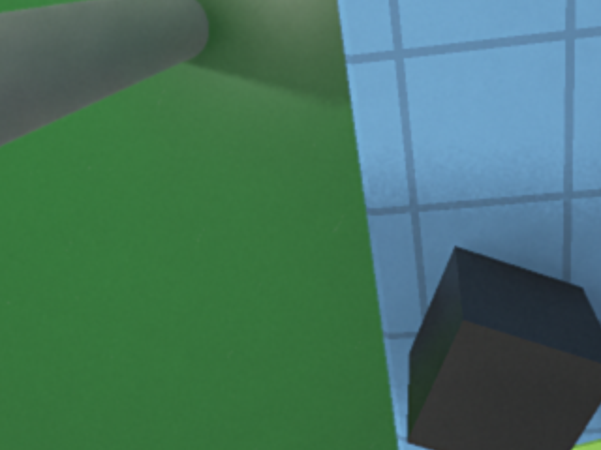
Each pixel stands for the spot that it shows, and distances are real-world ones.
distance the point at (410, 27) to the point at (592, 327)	9.4 cm
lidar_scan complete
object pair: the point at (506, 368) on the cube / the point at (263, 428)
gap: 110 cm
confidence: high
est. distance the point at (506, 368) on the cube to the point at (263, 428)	110 cm
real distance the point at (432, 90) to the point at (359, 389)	100.1 cm
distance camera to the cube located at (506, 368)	15.8 cm
